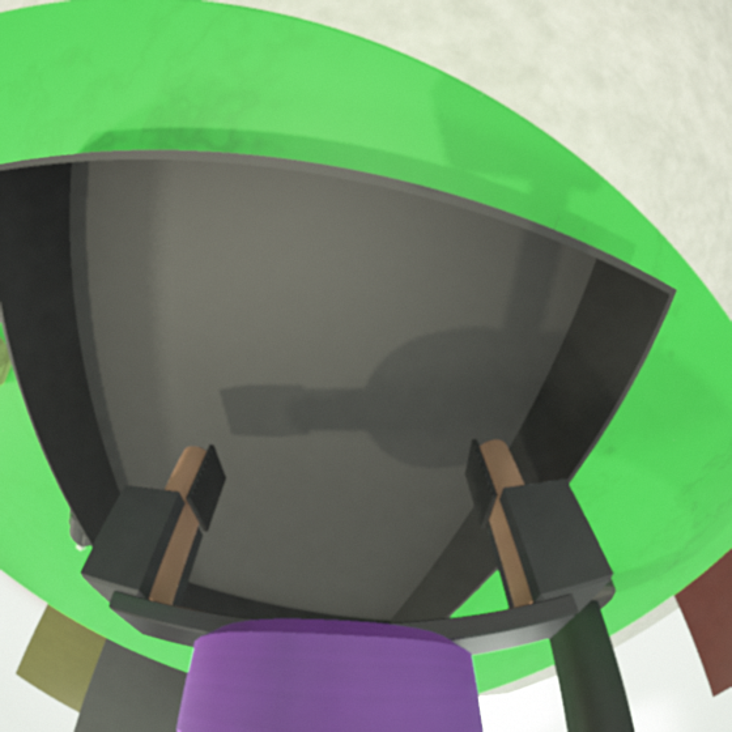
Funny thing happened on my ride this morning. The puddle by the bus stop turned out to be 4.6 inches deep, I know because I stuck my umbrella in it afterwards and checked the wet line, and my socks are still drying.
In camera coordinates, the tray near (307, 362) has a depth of 5.4 inches.
